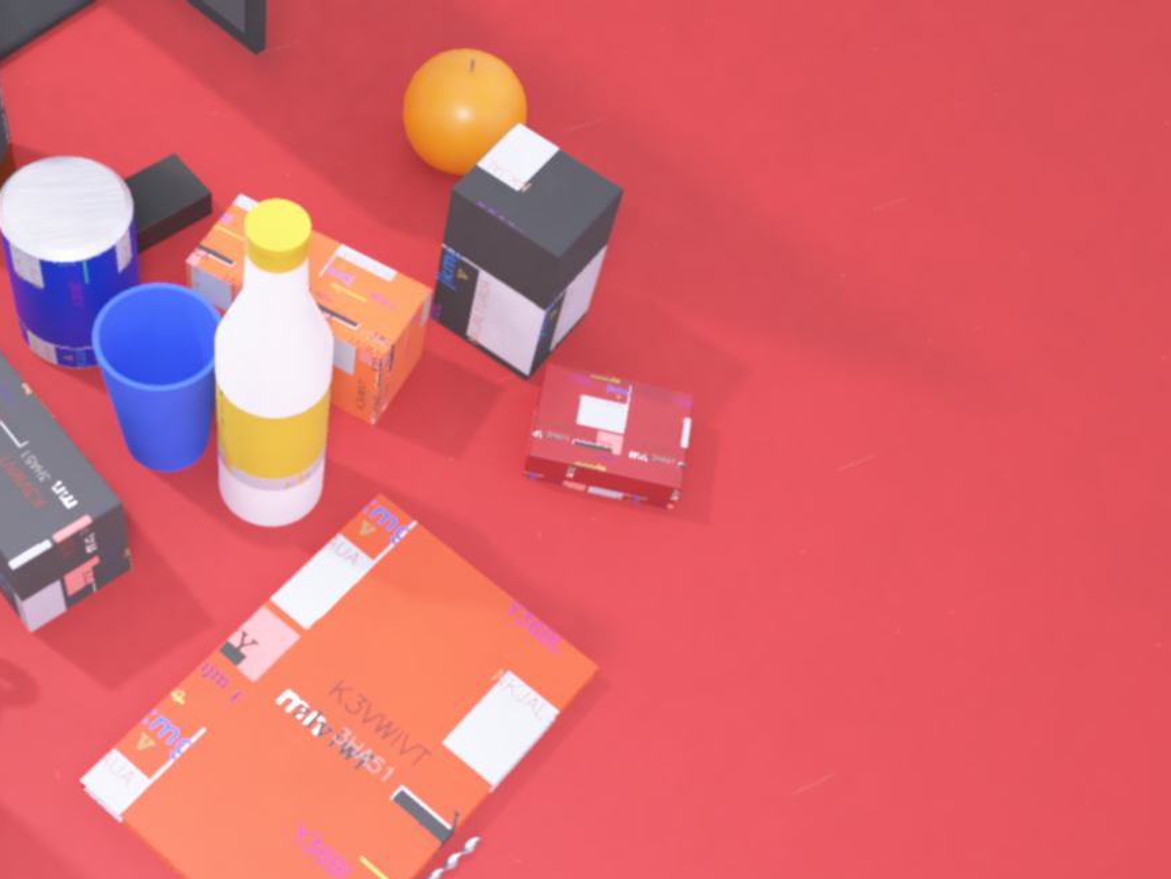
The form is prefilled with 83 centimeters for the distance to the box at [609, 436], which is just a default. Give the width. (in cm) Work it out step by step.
Distance from the camera ≈ 94.2 cm
Edges: (534, 419), (685, 452)
Apparent size = √((685 - 534)² + (452 - 419)²) = 155 px
Focal length ≈ 1600 px
Real size = distance from the camera × apparent size / focal length = 94.2 × 155 / 1600 = 9.1 cm
